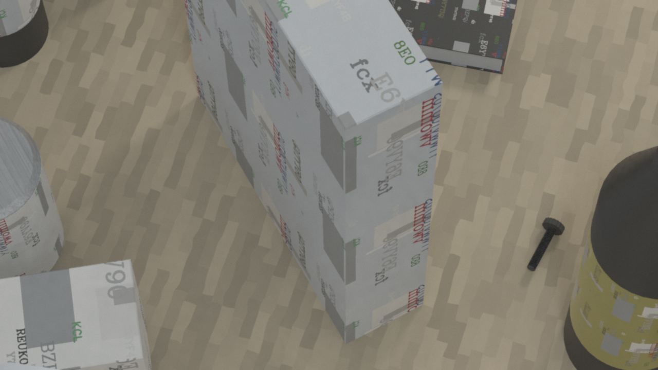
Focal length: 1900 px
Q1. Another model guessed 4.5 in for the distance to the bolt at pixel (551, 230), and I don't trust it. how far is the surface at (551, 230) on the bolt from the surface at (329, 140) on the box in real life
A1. 11.2 in.

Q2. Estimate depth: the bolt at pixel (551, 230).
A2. 48.1 in.

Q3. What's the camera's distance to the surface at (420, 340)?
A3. 47.3 in.

